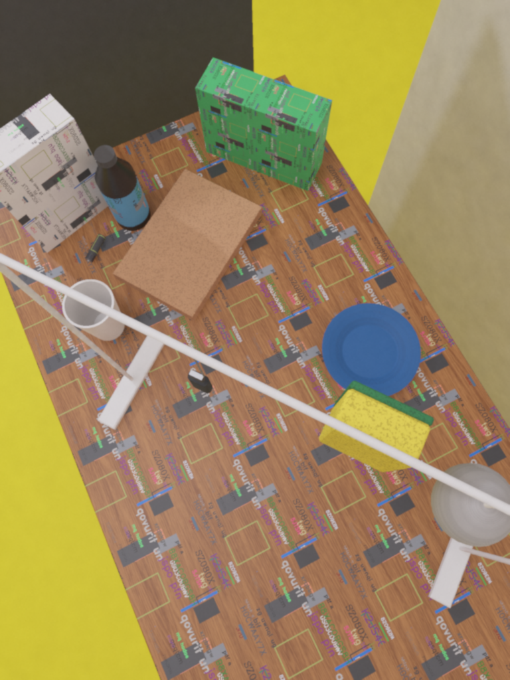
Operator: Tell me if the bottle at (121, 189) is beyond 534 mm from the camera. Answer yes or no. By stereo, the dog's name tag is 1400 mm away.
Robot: Yes.
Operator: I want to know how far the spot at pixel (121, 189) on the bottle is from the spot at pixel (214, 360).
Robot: About 538 mm.
